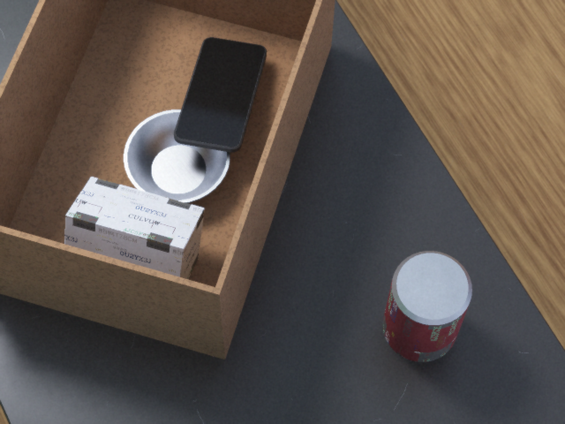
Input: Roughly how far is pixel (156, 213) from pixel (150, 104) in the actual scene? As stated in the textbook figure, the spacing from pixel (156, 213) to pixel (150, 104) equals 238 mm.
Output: 238 mm
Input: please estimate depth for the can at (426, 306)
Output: approximately 1561 mm
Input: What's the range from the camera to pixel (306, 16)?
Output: approximately 1829 mm
